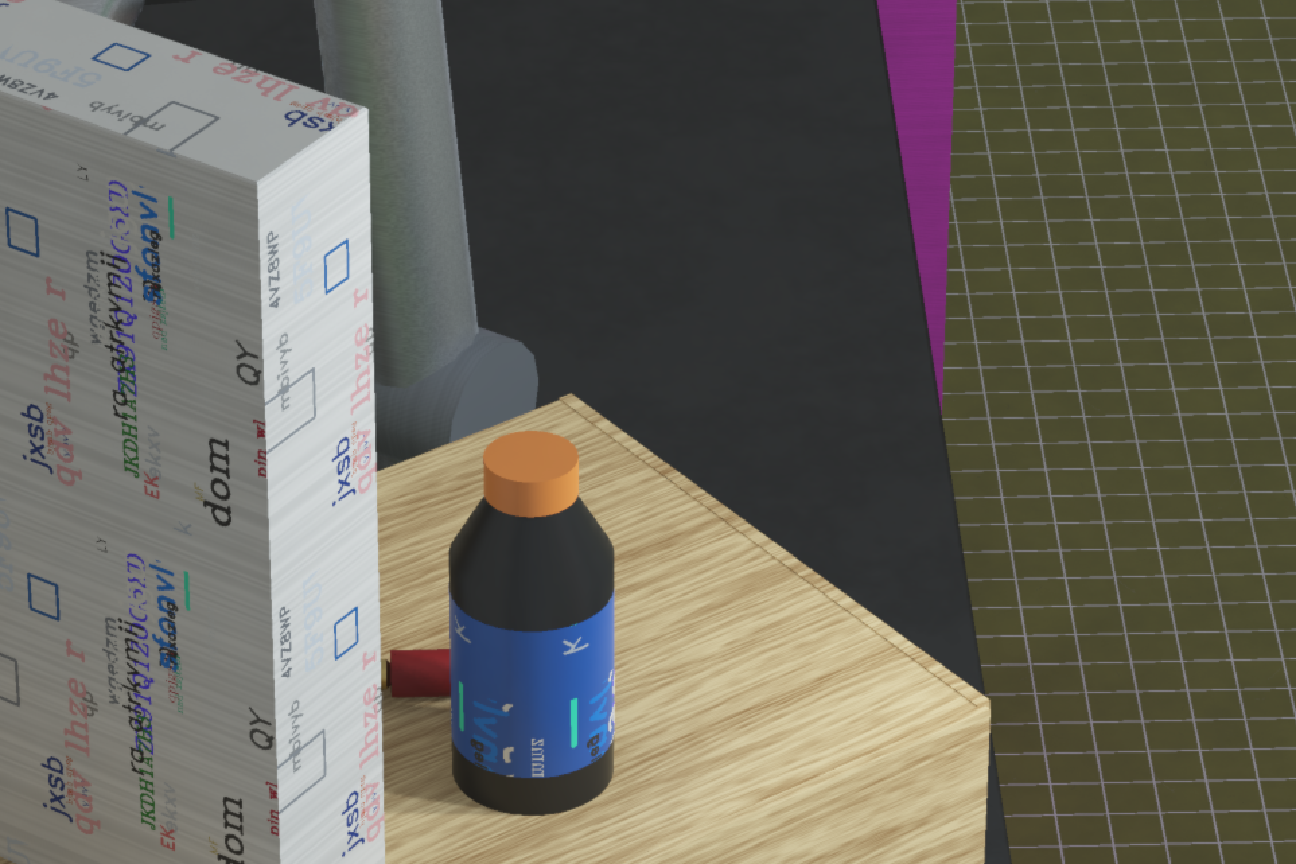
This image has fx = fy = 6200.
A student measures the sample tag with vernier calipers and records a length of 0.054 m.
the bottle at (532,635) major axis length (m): 0.13
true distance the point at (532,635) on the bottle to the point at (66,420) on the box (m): 0.18
